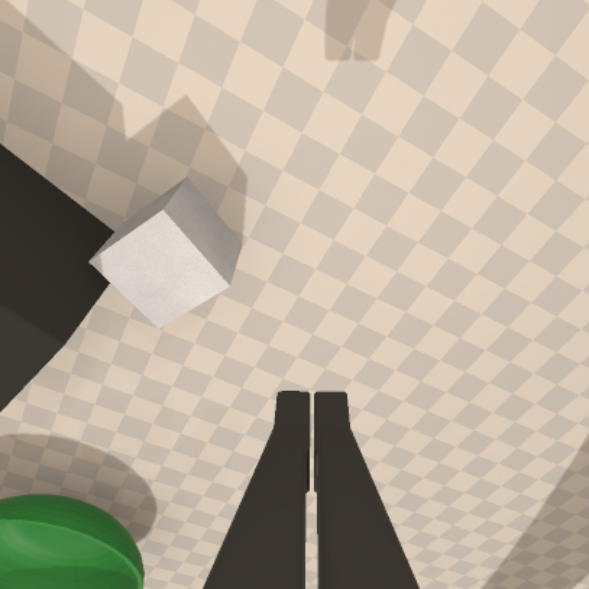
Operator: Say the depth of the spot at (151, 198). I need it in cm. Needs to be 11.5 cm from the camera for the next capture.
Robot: 18.7 cm.
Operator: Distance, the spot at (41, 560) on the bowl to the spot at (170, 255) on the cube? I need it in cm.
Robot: 28.8 cm.
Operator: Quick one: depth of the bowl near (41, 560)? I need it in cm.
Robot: 32.2 cm.
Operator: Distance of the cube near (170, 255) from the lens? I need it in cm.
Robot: 16.1 cm.
